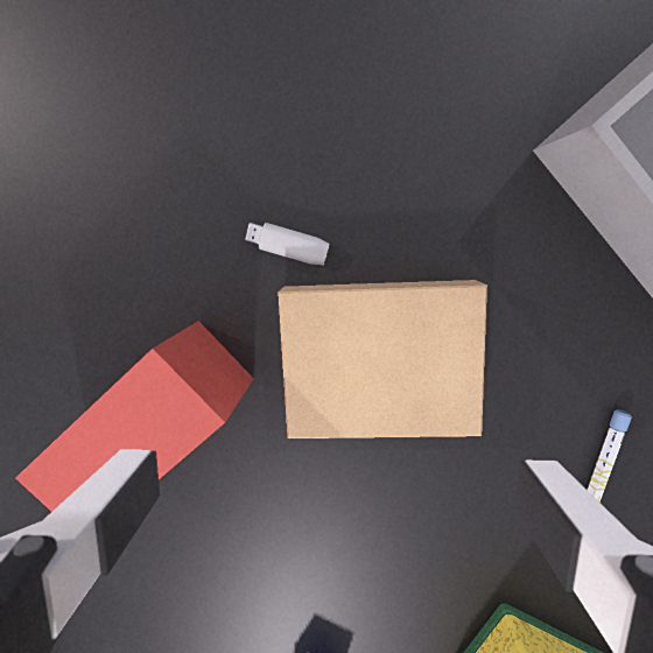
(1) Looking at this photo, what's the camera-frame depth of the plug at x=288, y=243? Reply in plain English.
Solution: The range from the camera to the plug at x=288, y=243 is 7.8in.
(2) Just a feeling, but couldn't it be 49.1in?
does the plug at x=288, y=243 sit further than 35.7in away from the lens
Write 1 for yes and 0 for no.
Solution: 0
